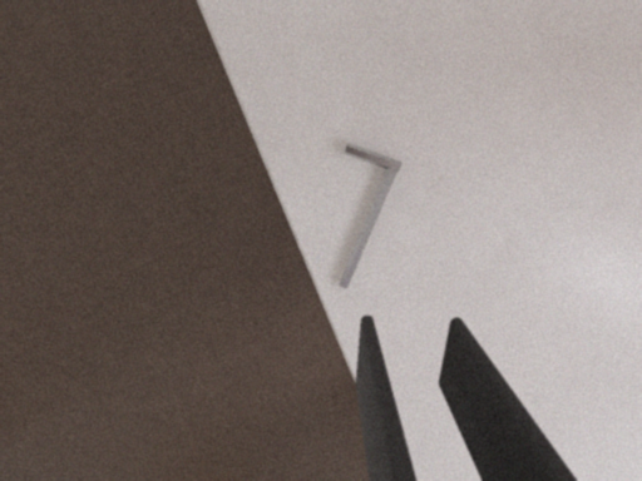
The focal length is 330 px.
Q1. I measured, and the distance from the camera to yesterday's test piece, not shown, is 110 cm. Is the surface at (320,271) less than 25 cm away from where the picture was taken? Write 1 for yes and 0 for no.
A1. 1

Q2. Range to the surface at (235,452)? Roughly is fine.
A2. 120 cm.

